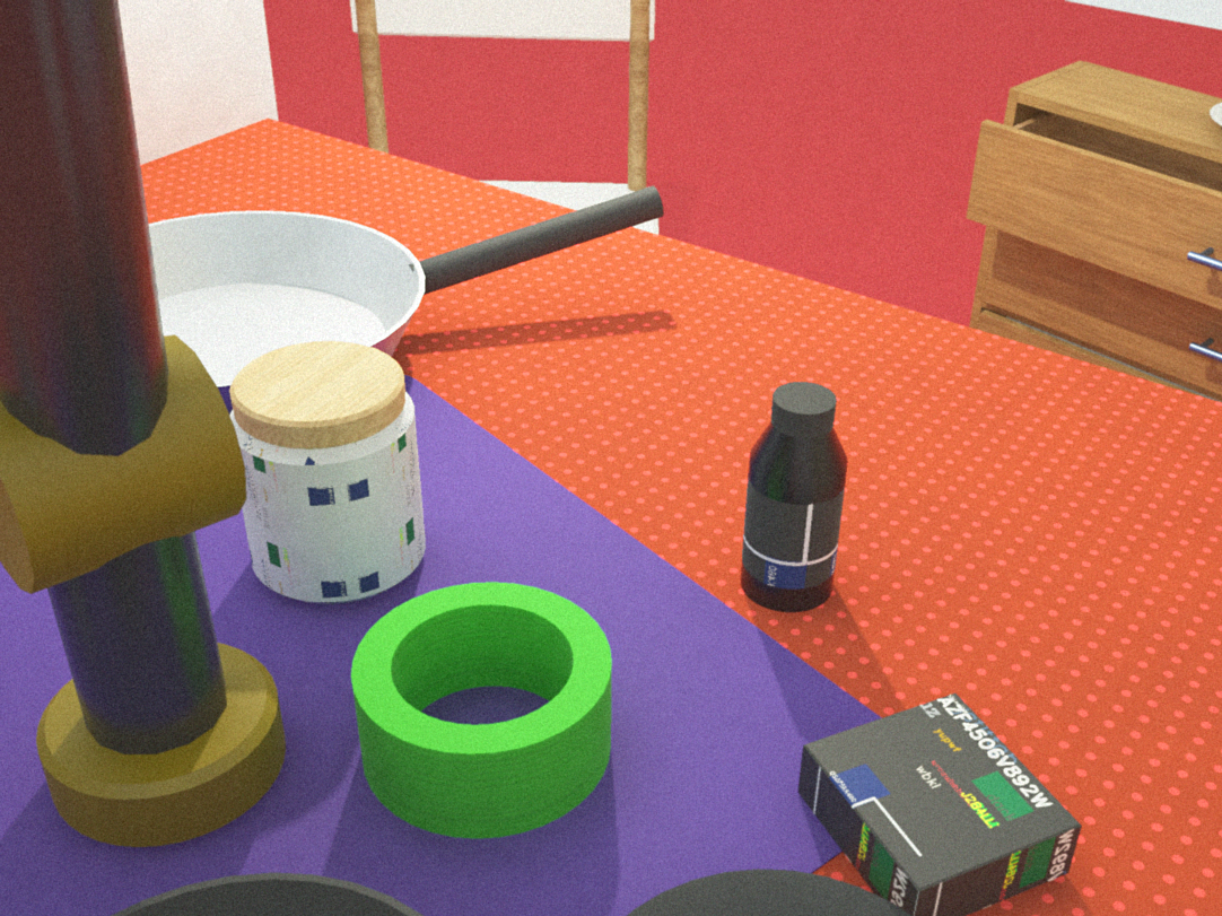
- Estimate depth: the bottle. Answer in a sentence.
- Along the camera's viewing axis, the bottle is 67cm out.
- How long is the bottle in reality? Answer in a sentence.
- Along its longest axis, the bottle measures 12cm.
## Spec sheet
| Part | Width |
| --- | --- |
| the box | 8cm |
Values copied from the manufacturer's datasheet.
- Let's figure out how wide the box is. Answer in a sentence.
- Measured across, the box comes to 8cm.
